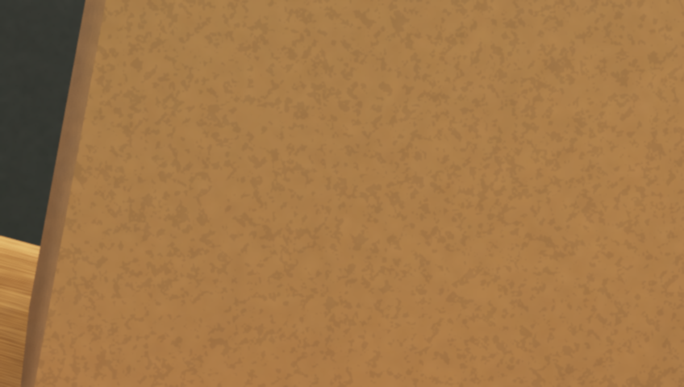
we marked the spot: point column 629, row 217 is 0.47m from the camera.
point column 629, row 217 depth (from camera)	0.47m
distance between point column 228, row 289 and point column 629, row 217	0.1m
